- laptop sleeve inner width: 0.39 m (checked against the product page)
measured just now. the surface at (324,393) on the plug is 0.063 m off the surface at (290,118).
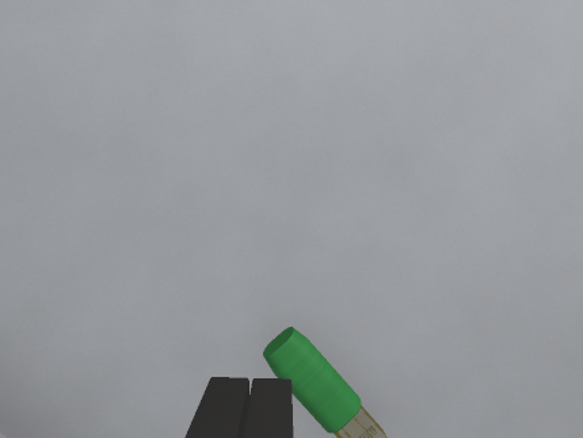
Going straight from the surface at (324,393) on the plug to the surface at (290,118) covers 0.063 m.
